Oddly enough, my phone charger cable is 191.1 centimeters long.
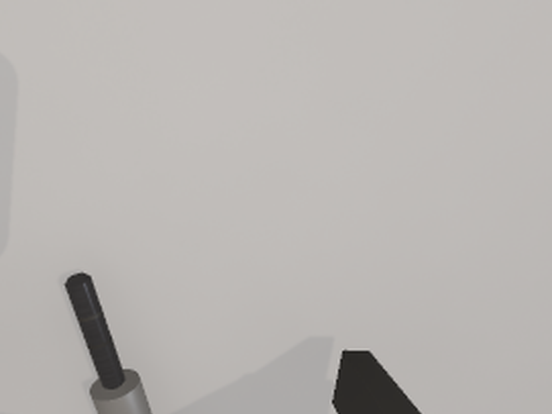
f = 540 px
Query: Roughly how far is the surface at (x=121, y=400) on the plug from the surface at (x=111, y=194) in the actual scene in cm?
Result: Approx. 4.8 centimeters
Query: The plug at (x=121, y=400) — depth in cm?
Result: Approx. 11.8 centimeters
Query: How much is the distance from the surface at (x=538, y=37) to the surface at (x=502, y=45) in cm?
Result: Approx. 0.7 centimeters
